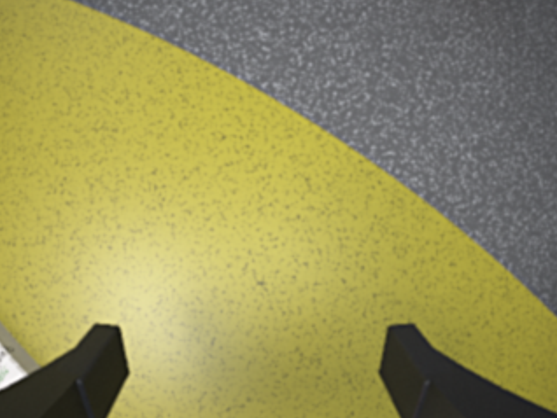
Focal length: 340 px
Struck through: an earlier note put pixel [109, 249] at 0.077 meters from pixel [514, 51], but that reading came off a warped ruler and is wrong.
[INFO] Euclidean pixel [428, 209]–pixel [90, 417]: 0.18 meters
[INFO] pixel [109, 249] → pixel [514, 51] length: 1.835 meters
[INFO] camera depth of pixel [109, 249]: 0.153 meters
